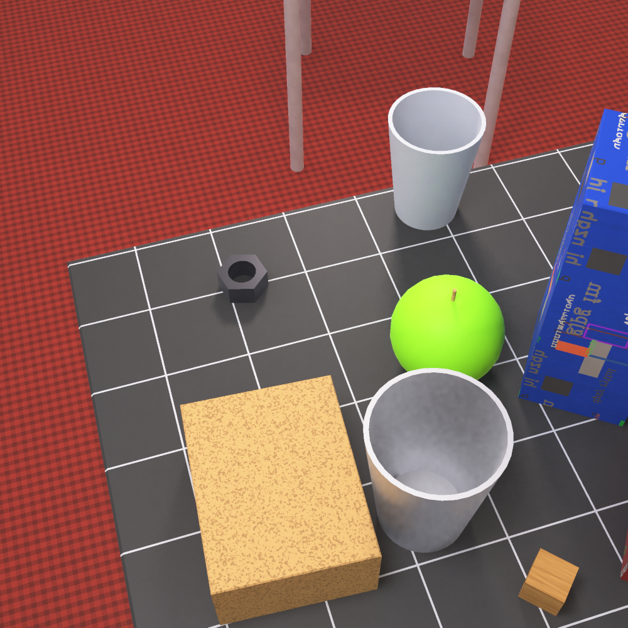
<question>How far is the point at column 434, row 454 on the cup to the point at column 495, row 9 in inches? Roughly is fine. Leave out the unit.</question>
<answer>74</answer>
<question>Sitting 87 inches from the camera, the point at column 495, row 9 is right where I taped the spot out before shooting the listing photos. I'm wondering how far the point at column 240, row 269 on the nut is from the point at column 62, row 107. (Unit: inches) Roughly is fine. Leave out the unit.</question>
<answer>59</answer>
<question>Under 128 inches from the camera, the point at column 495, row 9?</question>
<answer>yes</answer>
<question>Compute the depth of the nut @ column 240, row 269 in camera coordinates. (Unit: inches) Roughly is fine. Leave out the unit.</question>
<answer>27</answer>
